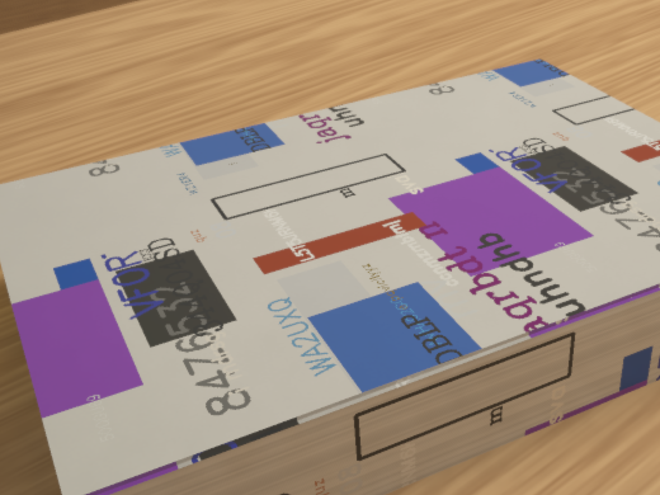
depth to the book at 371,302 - 19.1 cm
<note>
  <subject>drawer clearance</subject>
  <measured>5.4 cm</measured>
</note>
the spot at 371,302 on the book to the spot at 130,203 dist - 7.8 cm
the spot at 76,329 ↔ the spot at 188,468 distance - 4.9 cm
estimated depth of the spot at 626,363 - 19.6 cm
